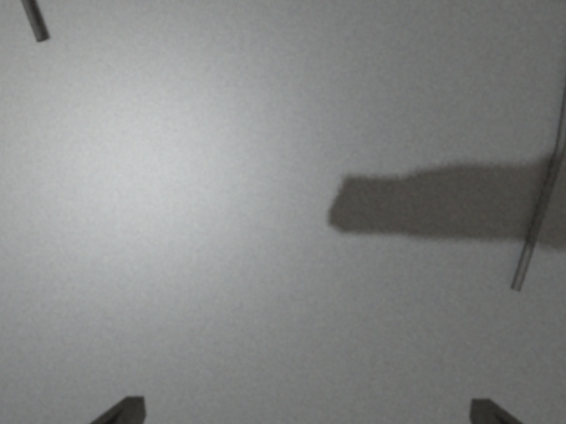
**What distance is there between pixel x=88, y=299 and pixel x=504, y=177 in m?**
Approximately 0.209 m.

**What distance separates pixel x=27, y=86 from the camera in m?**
Approximately 0.243 m.

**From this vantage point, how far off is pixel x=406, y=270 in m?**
Approximately 0.247 m.

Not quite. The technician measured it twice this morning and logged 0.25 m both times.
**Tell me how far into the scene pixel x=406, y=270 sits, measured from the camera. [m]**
0.25 m.

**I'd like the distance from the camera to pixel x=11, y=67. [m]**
Approximately 0.244 m.

